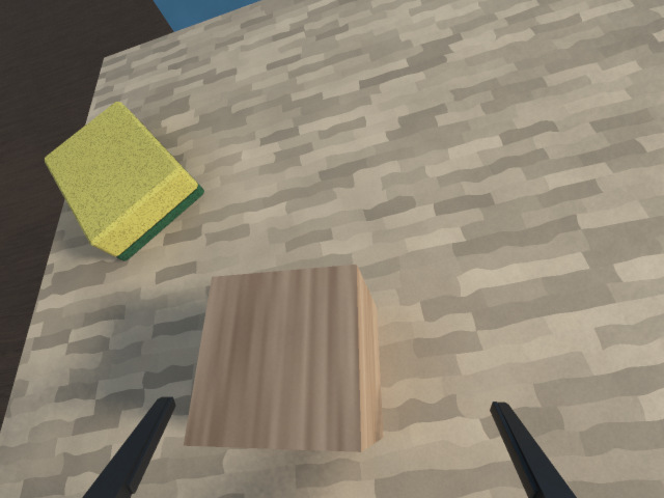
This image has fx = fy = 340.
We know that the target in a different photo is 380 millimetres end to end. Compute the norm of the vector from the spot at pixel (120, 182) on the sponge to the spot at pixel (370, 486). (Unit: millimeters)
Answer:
201 millimetres
